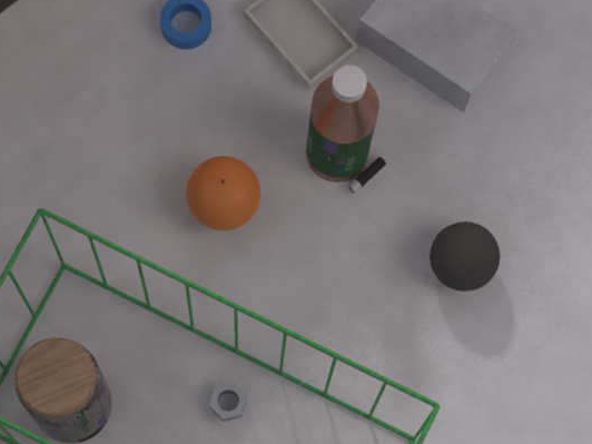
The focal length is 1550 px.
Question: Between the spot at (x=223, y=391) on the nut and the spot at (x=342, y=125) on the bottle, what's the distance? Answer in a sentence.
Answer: Taking depth into account, the spot at (x=223, y=391) on the nut and the spot at (x=342, y=125) on the bottle are 0.28 m apart.

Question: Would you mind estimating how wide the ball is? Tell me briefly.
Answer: In reality, the ball is 0.06 m wide.

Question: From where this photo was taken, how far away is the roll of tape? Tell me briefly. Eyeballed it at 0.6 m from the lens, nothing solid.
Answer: The roll of tape sits 1.57 m from the camera.

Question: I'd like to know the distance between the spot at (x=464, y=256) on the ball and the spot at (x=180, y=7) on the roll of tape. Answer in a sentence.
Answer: Between the spot at (x=464, y=256) on the ball and the spot at (x=180, y=7) on the roll of tape, the distance is 0.39 m.

